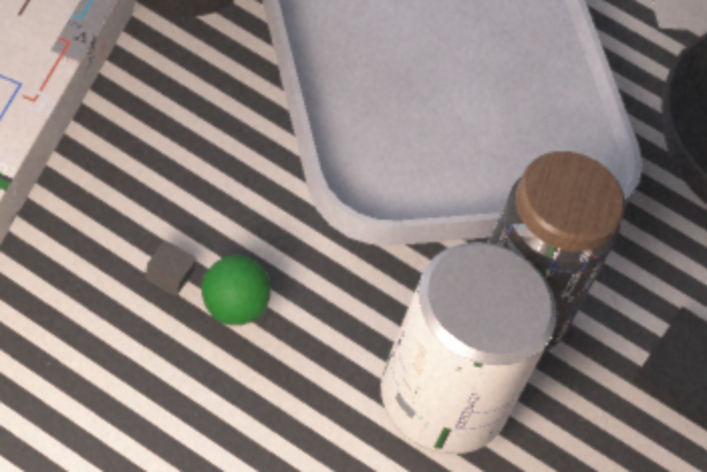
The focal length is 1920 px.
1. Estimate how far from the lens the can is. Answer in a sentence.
The camera is 38.8 in from the can.
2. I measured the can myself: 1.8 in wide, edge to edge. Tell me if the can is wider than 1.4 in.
Yes.
